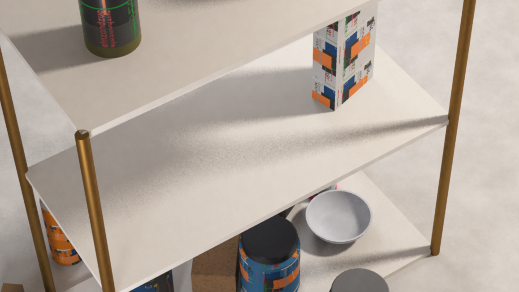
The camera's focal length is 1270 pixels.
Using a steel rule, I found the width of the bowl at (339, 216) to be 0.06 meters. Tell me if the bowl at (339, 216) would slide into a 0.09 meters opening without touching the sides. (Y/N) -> Y.
